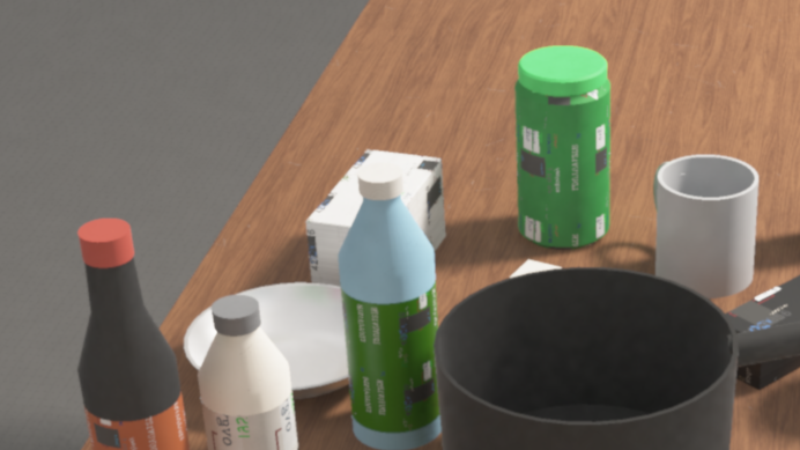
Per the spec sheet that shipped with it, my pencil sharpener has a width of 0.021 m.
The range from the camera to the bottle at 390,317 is 1.24 m.
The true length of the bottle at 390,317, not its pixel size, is 0.21 m.
